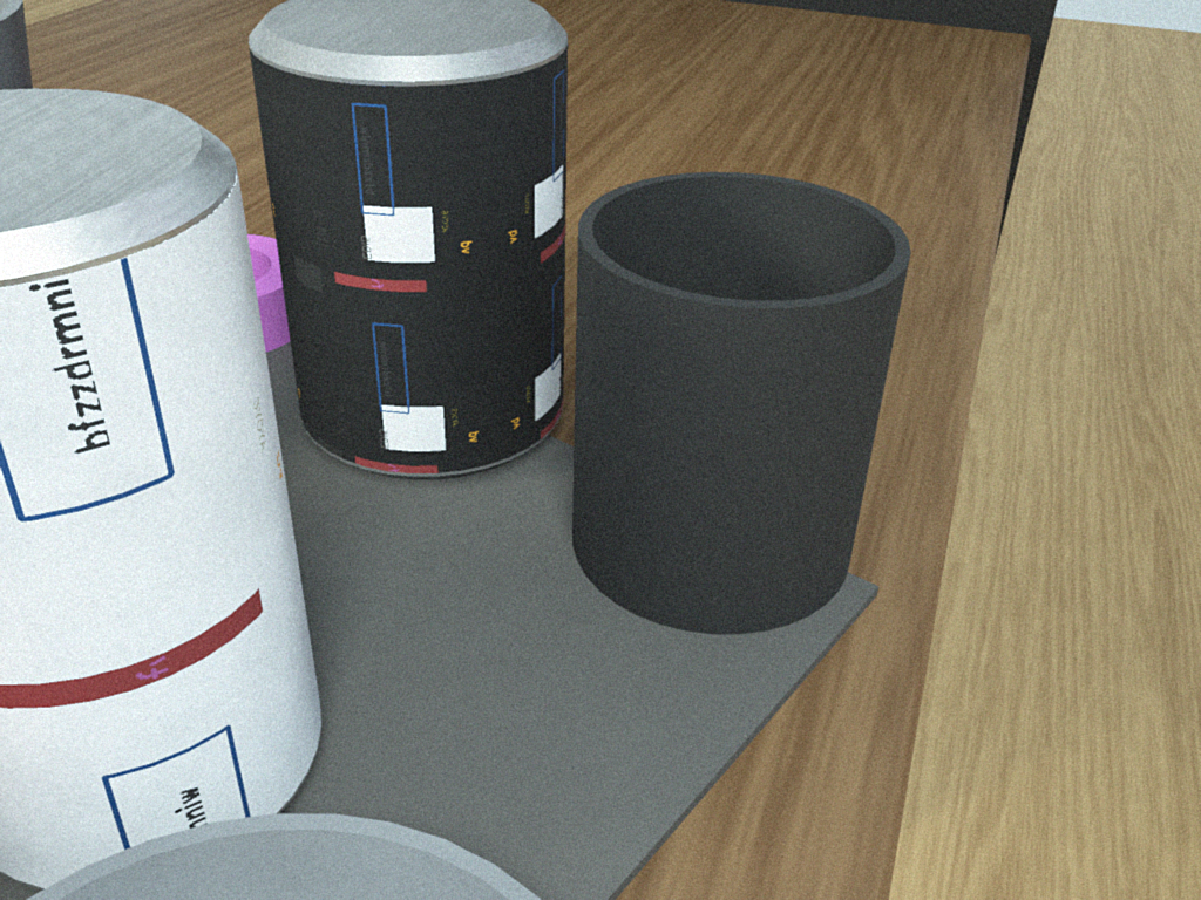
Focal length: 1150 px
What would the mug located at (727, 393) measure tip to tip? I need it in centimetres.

around 10.6 cm

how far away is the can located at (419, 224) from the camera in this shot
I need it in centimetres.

around 25.9 cm

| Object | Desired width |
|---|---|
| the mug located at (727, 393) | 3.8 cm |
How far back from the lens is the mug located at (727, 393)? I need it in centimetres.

around 22.3 cm

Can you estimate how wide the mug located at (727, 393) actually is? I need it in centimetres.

around 6.5 cm

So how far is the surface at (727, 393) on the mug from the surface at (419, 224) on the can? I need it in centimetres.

around 8.5 cm

